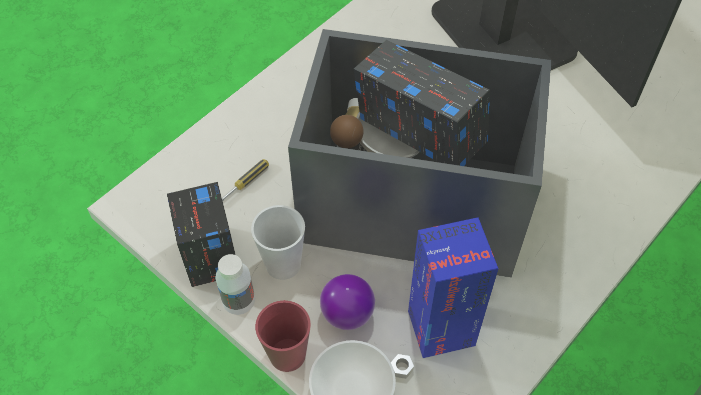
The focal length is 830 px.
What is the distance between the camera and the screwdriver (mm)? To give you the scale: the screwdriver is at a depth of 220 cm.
2200 millimeters
